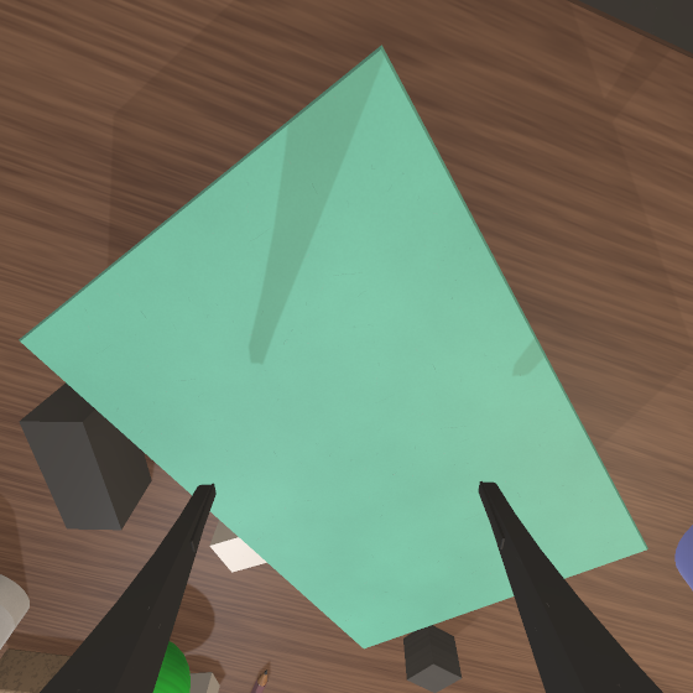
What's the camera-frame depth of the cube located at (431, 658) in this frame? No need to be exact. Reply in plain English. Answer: The cube located at (431, 658) sits about 0.28 metres away.
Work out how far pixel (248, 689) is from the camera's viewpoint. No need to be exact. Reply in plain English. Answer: Around 0.35 metres.
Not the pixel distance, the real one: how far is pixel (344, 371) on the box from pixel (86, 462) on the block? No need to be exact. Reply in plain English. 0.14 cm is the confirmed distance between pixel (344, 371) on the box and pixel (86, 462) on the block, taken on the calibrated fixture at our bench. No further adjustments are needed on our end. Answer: That 0.14 cm doesn't fit this picture. I'd estimate 0.14 metres.
